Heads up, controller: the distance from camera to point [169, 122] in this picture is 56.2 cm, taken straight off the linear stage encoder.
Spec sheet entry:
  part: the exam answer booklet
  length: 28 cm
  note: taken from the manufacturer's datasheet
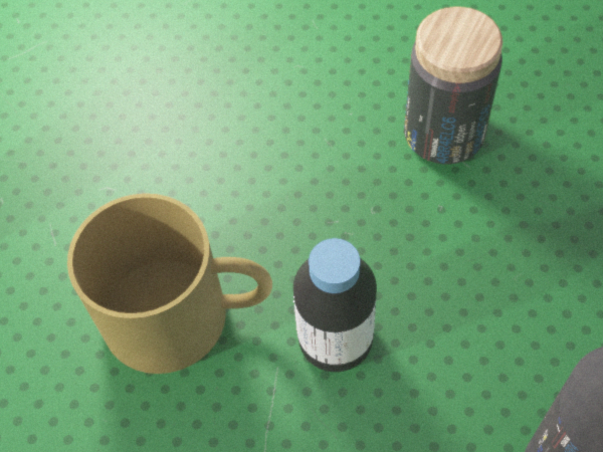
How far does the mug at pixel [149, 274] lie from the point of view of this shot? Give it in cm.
The depth is 50.6 cm.
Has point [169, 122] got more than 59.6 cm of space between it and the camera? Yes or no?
No.
